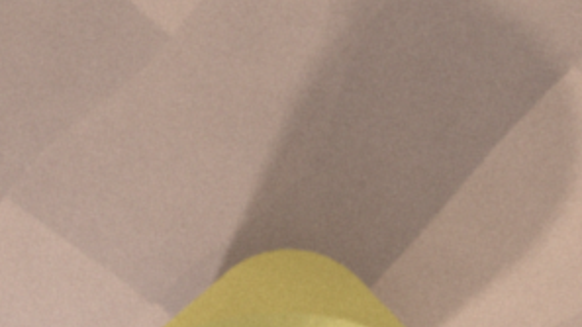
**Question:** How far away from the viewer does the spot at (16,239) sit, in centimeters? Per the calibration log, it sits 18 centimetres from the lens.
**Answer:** 18 centimetres from the camera.

